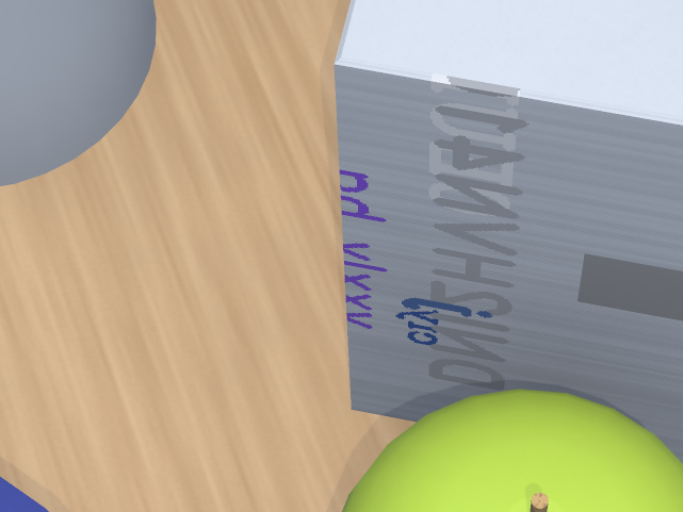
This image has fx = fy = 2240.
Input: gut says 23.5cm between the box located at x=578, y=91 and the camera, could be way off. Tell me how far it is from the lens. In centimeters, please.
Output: 30.3
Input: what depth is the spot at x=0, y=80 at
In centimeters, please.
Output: 40.5
